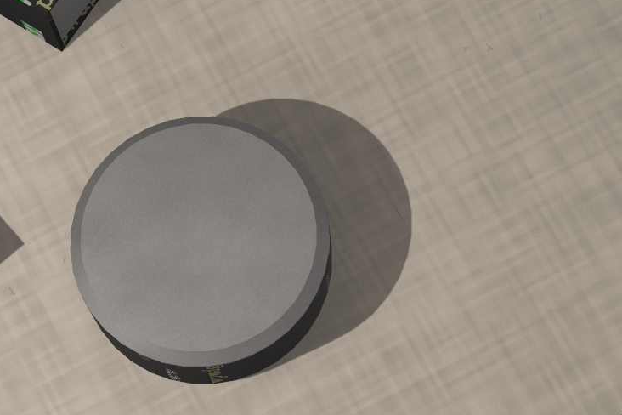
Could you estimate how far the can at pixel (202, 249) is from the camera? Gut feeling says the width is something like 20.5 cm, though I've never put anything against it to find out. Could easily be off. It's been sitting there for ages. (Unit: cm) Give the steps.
Physical span ~ 8.4 cm
Edge pixels: (73, 271), (328, 229)
Span in the image = sqrt((328 - 73)**2 + (271 - 229)**2) = 258 px
Focal length ~ 2000 px
Distance from the camera = focal length * physical span / span in the image = 2000 * 8.4 / 258 = 65.1 cm
